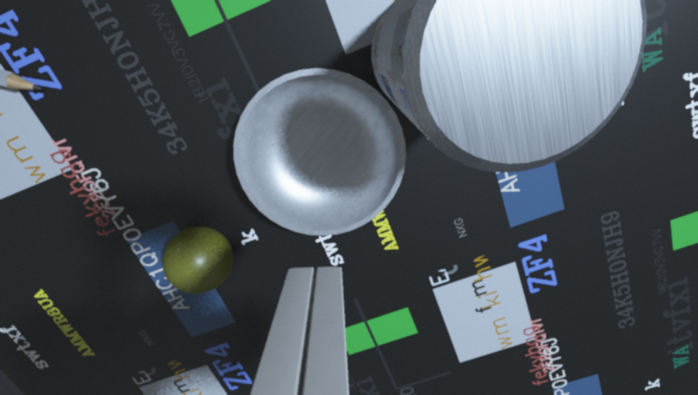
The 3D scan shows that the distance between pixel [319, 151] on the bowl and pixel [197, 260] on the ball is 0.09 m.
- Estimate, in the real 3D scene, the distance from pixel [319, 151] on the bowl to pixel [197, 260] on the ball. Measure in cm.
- The answer is 9 centimetres.
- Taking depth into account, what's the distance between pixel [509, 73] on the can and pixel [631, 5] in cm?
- I get 3.2 centimetres.
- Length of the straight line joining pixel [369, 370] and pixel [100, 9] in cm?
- I get 28.1 centimetres.
